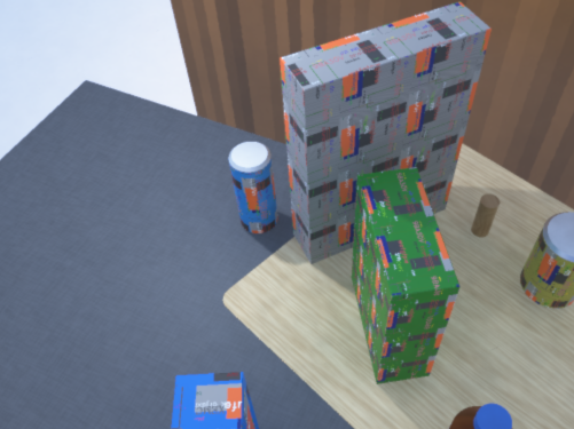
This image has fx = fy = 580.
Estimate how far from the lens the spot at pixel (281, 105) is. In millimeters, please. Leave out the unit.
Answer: 1298
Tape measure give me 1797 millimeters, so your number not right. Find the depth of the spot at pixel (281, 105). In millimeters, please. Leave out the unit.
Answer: 1797
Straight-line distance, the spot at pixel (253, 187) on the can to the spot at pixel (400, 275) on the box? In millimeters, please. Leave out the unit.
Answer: 377
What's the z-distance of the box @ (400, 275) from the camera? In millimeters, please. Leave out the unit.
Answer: 735
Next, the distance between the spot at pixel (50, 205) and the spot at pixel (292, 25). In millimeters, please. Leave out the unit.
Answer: 767
